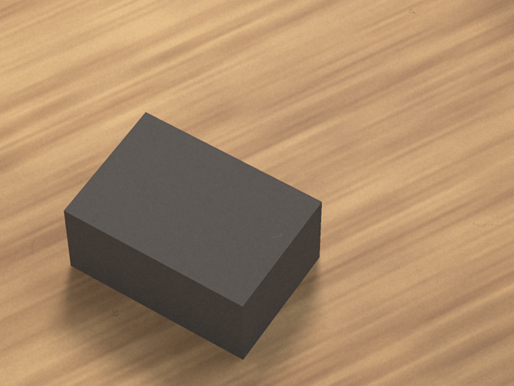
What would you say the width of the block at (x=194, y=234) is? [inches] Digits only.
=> 2.8
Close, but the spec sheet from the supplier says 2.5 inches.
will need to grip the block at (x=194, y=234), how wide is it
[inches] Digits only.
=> 2.5
